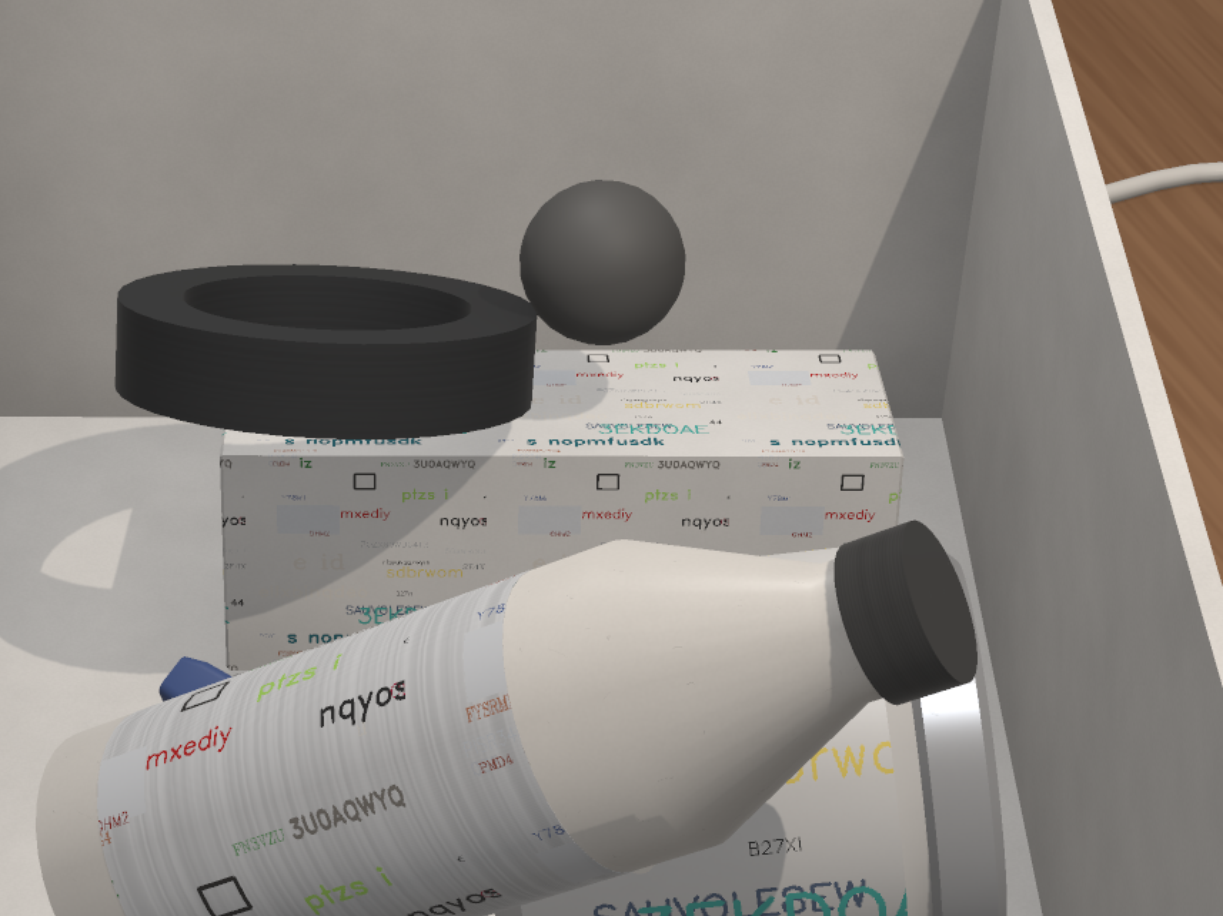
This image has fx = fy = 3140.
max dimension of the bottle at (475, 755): 183 millimetres
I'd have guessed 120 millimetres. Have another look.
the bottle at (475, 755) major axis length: 183 millimetres
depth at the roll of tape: 769 millimetres
